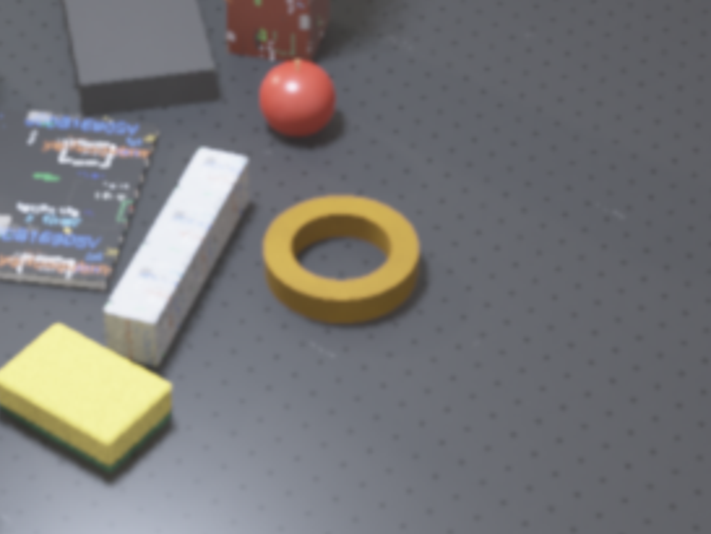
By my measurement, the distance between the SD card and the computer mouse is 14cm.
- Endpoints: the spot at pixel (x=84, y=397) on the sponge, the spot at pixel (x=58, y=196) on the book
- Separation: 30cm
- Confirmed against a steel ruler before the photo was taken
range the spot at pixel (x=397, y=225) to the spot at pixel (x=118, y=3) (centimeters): 44
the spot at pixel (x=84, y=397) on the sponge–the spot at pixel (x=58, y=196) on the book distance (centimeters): 30
